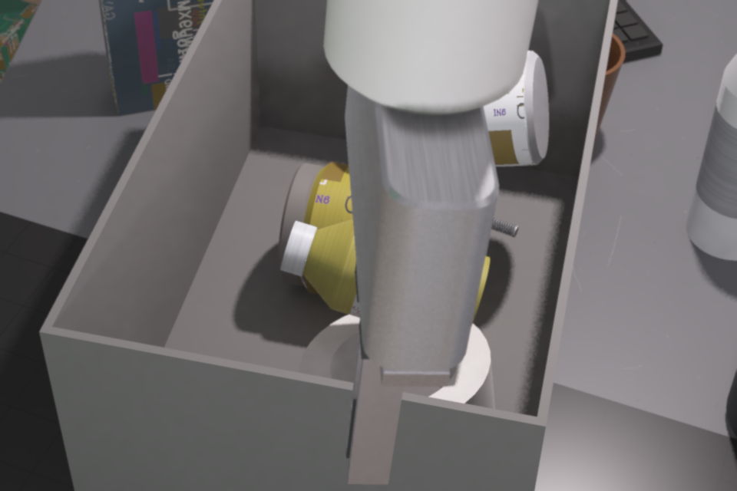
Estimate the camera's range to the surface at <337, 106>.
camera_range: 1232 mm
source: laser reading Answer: 1232 mm
